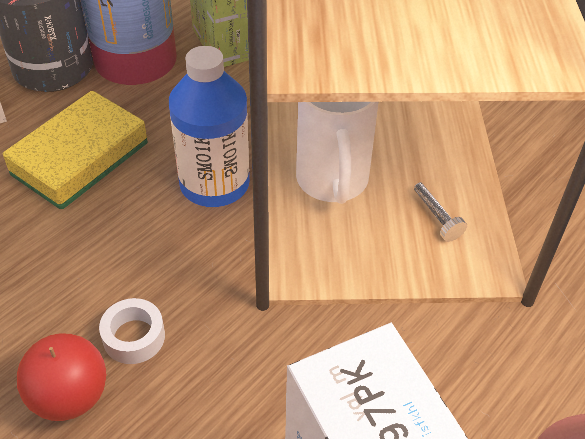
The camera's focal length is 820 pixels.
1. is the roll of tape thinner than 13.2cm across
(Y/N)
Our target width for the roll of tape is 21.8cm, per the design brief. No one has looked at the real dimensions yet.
Y.
